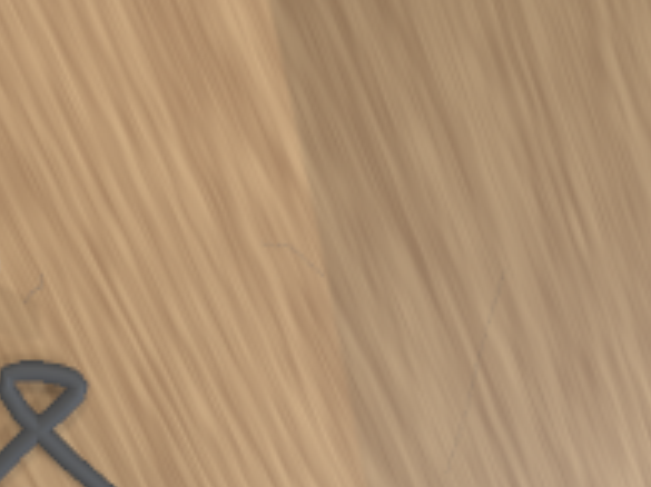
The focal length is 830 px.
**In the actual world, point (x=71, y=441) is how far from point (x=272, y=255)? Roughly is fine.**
8 centimetres

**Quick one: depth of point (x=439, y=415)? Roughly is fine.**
25 centimetres

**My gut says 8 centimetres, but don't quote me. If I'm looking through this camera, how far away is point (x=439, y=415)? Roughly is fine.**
25 centimetres

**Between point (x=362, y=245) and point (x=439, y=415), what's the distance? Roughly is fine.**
6 centimetres

